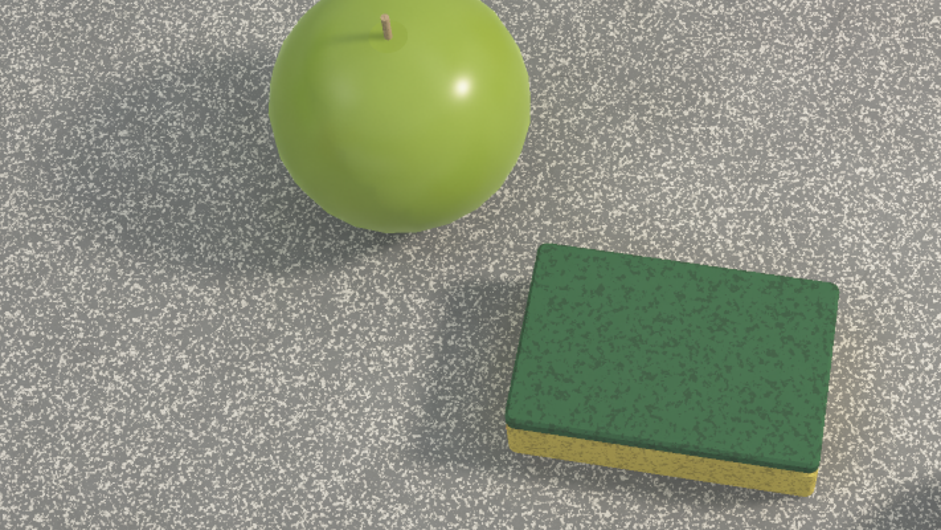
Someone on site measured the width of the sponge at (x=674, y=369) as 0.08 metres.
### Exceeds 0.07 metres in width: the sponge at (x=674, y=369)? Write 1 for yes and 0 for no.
1

